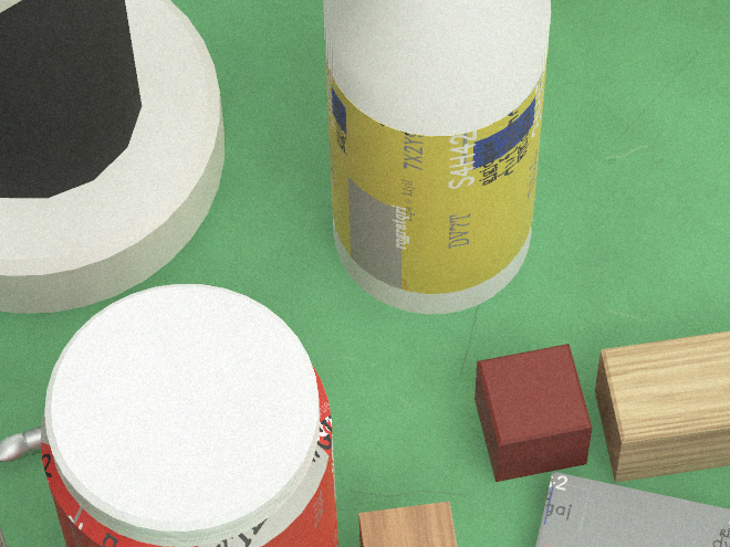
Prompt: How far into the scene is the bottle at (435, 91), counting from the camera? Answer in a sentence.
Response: The camera is 776 mm from the bottle at (435, 91).

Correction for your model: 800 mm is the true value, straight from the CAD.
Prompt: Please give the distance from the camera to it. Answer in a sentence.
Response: That's given as 800 mm.

